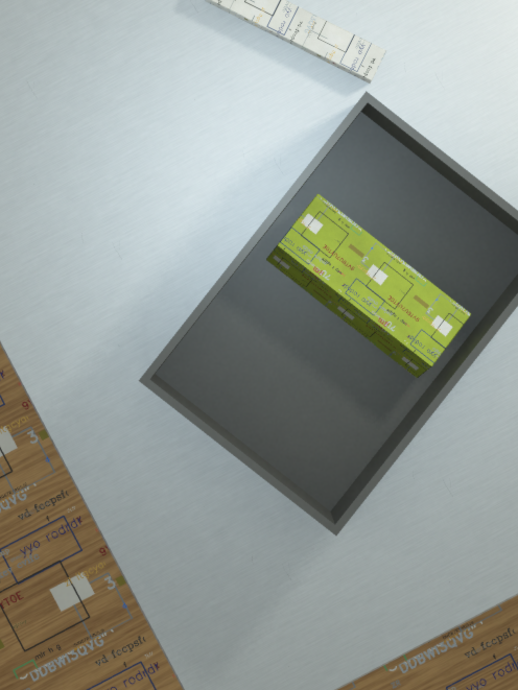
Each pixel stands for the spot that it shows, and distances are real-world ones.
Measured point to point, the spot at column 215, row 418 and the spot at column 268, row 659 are 0.27 metres apart.
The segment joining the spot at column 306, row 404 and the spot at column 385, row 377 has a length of 0.09 metres.
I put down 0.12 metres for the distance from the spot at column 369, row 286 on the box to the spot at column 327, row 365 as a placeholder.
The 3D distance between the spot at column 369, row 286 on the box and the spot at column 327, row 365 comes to 0.13 metres.
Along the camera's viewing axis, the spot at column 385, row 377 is 3.1 metres out.
